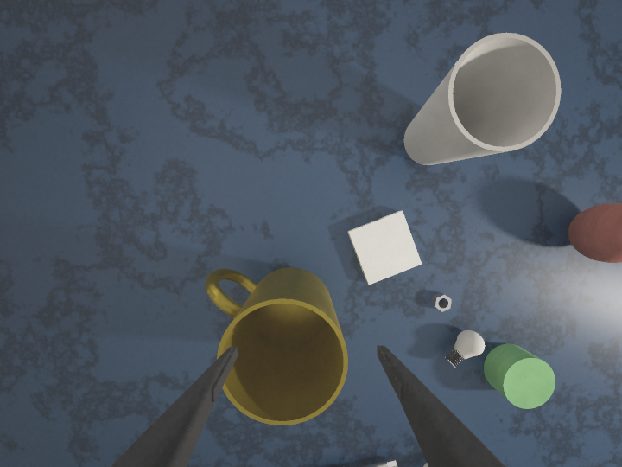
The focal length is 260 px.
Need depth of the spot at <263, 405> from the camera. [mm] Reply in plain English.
That's 181 millimetres.
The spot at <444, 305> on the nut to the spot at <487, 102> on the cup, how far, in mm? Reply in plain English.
I get 193 millimetres.
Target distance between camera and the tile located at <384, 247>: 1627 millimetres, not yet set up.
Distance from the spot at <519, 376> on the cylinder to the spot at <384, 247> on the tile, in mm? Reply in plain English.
I get 182 millimetres.
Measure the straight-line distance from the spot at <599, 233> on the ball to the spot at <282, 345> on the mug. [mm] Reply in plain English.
Somewhere around 316 millimetres.
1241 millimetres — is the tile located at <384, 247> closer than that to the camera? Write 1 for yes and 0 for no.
1
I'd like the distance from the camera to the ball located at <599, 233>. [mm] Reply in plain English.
233 millimetres or so.
